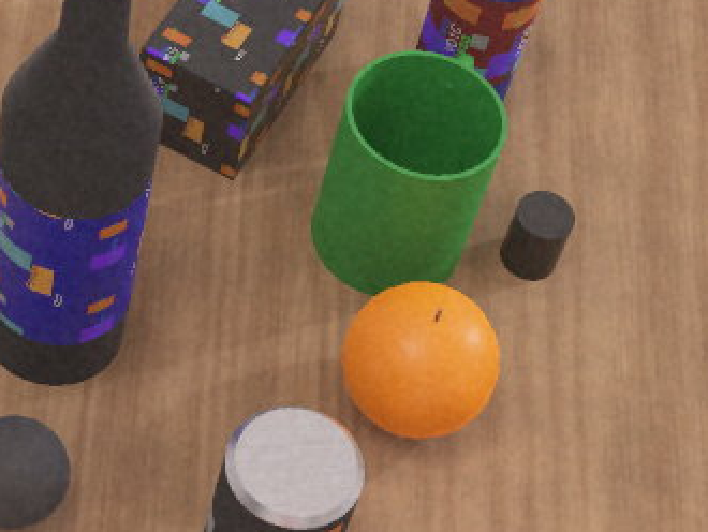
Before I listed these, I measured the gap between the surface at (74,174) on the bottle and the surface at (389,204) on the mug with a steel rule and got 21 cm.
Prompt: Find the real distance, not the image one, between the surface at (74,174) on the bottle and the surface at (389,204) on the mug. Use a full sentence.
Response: A string stretched from the surface at (74,174) on the bottle to the surface at (389,204) on the mug would measure 21 cm.

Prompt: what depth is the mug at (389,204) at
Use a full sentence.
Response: The mug at (389,204) is at a depth of 117 cm.

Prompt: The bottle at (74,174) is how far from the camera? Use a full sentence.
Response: The bottle at (74,174) has a depth from the camera of 101.9 cm.

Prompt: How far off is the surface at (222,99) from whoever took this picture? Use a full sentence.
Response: Seen from the camera, the surface at (222,99) lies at a depth of 121.5 cm.

